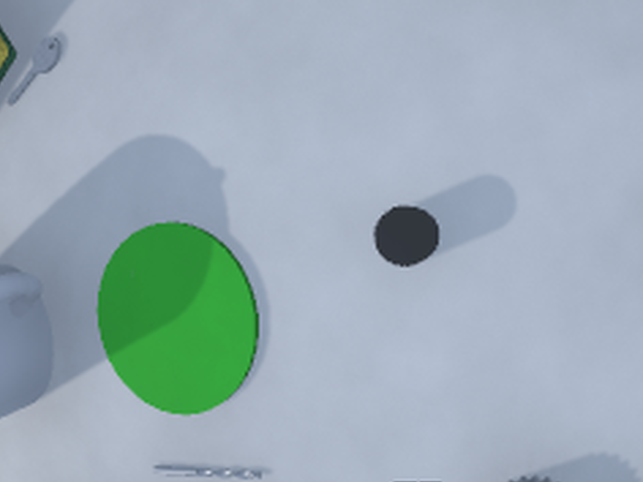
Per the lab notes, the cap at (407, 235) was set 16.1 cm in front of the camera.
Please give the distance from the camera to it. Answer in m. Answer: 0.161 metres
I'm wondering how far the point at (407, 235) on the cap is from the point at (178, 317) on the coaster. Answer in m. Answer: 0.092 metres
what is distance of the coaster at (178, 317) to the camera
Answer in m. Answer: 0.201 metres
